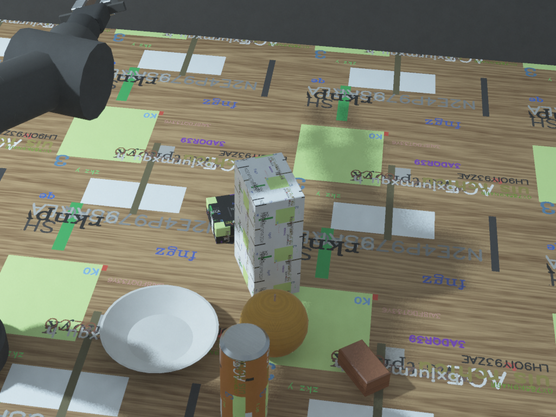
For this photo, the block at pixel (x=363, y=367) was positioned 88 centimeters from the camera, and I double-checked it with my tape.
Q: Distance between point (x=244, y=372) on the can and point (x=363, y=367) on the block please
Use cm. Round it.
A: about 14 centimeters
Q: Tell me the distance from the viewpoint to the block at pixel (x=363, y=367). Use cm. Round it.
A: 88 centimeters
